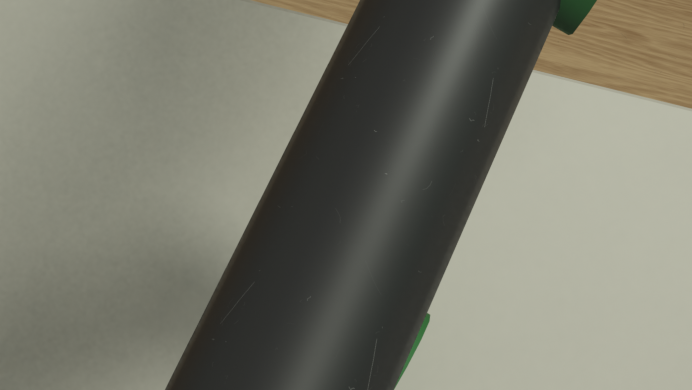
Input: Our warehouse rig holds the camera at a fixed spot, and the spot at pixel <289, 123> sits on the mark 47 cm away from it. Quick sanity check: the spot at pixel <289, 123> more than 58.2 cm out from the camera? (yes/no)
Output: No
